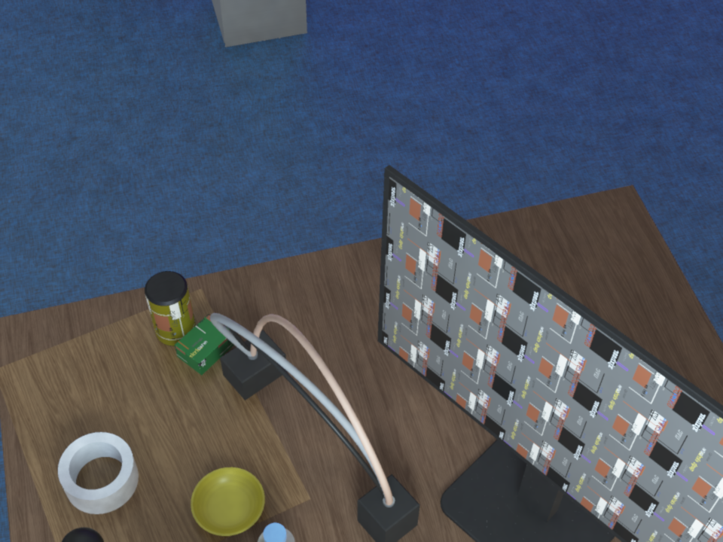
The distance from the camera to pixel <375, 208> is 295.2cm.
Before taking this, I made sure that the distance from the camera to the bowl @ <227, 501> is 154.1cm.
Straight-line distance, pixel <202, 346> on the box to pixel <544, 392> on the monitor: 60.3cm.
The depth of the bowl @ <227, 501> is 154.1cm.
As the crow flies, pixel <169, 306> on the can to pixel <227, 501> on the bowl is 30.7cm.
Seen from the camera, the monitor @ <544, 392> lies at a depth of 128.7cm.
